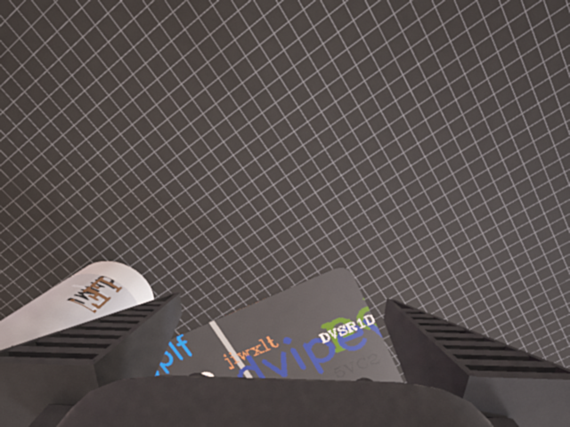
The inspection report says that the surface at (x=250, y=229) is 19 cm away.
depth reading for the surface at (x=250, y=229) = 19 cm
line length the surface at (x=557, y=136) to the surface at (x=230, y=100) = 22.2 cm
